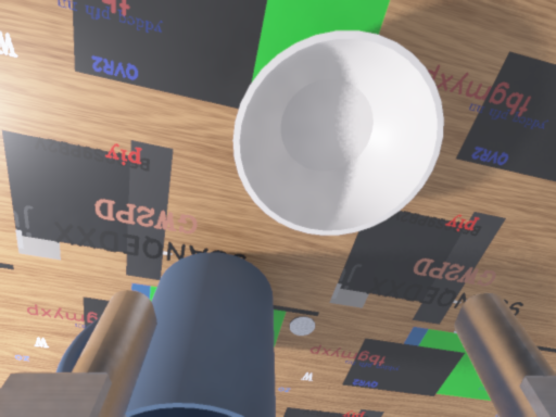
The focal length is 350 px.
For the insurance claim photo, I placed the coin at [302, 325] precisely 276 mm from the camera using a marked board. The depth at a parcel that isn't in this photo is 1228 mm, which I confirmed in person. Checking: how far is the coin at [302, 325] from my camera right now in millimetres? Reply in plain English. The depth of the coin at [302, 325] is 276 mm.
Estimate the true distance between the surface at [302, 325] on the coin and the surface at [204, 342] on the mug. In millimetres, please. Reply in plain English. The Euclidean distance from the surface at [302, 325] on the coin to the surface at [204, 342] on the mug measures 118 mm.
